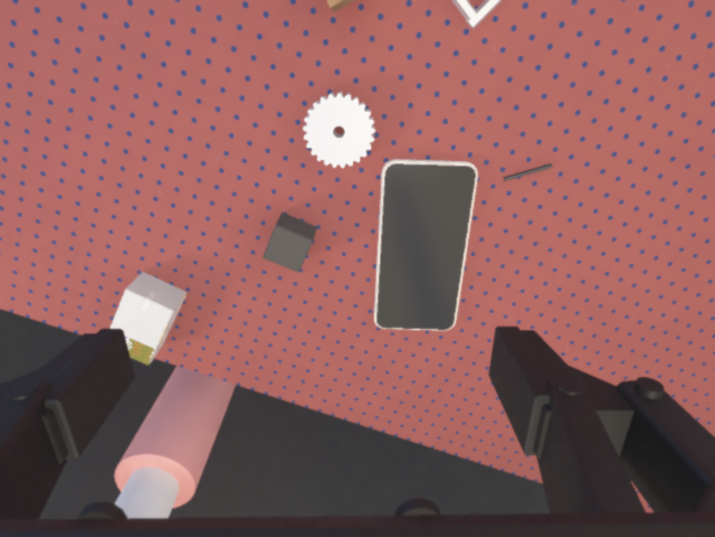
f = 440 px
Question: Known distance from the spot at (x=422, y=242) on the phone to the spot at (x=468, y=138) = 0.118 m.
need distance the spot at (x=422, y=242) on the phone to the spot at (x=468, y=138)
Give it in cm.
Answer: 11.8 centimetres.

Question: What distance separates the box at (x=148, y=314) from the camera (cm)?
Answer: About 49.7 centimetres.

